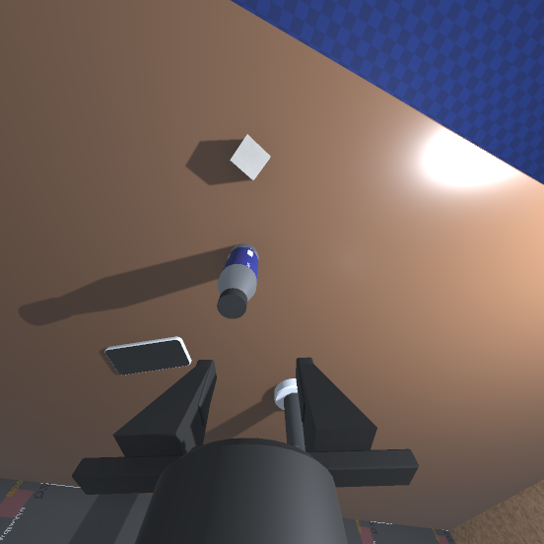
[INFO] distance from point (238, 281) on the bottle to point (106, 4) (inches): 12.6
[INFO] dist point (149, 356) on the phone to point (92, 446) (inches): 15.8
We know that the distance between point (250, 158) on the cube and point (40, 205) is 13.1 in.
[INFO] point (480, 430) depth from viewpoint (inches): 24.4
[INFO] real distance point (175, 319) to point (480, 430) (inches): 36.5
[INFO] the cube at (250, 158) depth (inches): 10.6
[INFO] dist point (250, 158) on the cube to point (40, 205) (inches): 13.1
